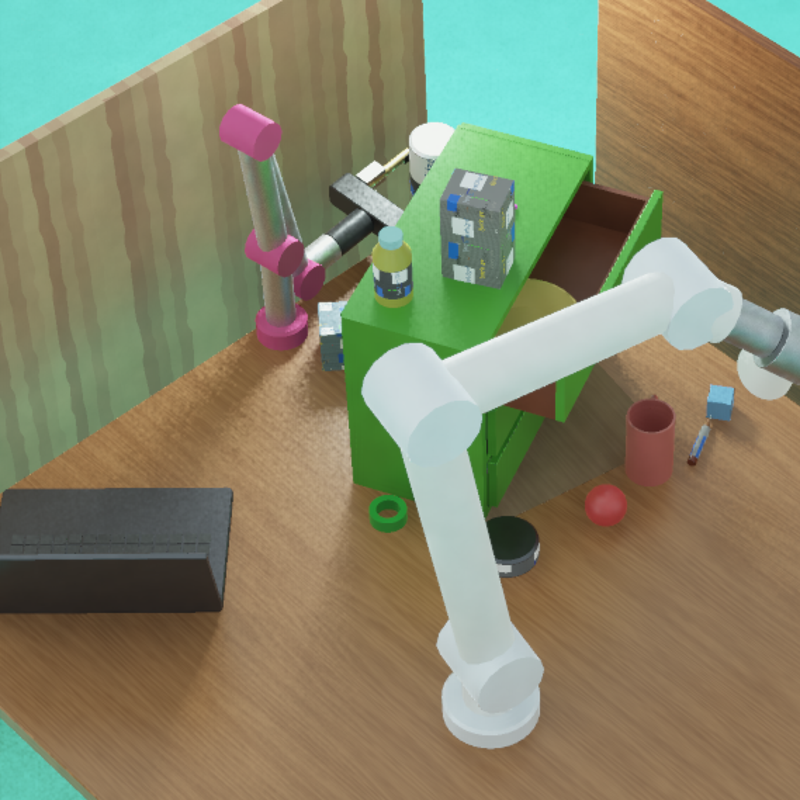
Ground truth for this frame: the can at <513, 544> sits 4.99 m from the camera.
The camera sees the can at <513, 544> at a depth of 4.99 m.
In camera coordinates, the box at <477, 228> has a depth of 4.79 m.
